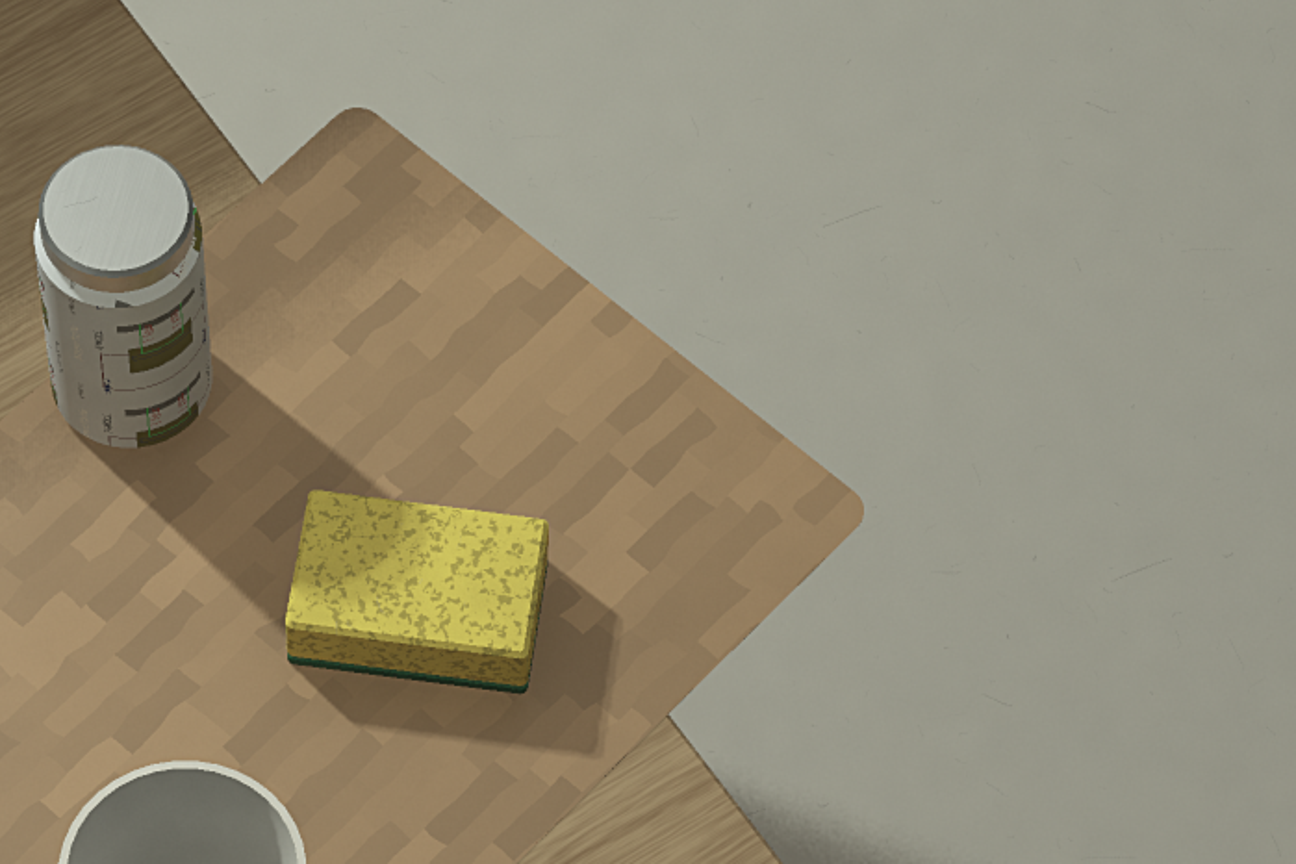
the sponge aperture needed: 0.2 feet
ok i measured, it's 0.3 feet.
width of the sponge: 0.3 feet
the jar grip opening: 0.3 feet
